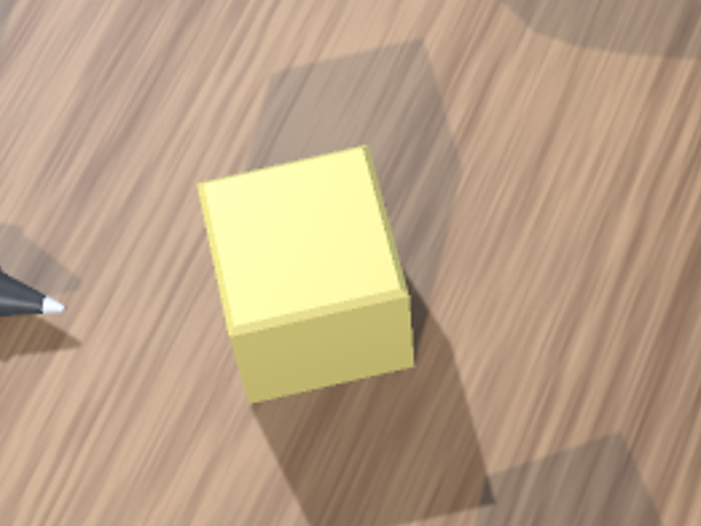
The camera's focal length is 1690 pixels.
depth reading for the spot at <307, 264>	298 millimetres
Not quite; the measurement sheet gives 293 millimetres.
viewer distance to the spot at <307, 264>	293 millimetres
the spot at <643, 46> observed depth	347 millimetres
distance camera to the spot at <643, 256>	325 millimetres
